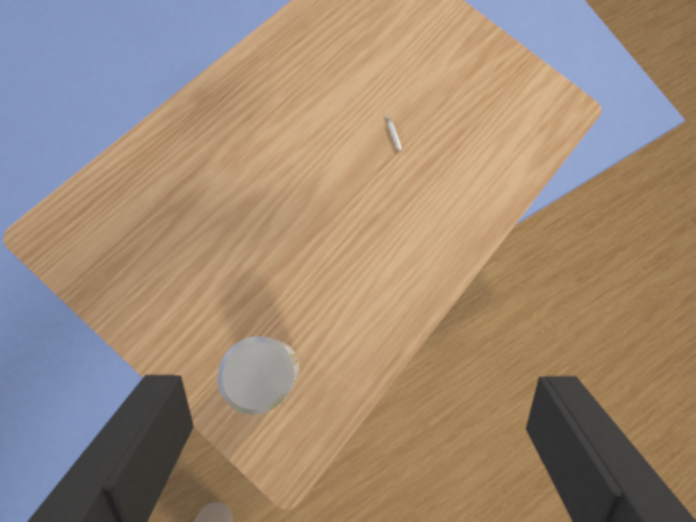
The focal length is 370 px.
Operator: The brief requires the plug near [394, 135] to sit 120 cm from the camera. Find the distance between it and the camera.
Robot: Roughly 45.9 cm
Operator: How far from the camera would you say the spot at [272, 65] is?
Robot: Roughly 47.5 cm
